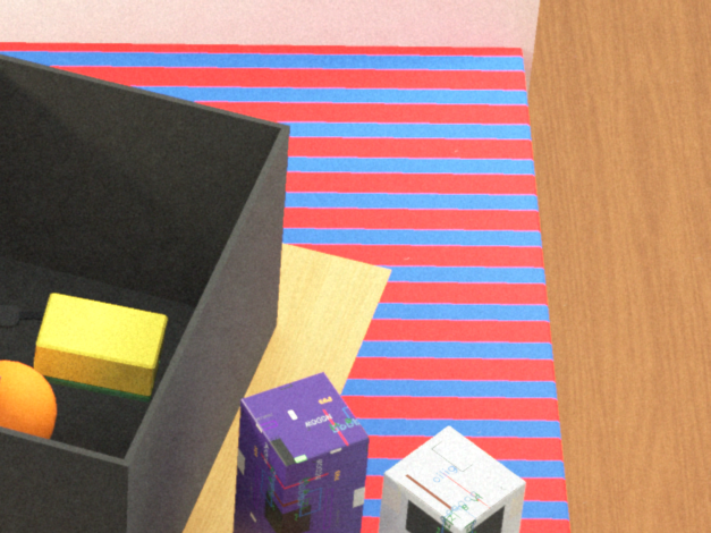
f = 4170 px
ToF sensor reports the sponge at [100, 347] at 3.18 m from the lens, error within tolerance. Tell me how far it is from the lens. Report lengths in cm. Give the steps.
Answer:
Depth ~ 318.0 cm (given)
So the depth is 318.0 cm.
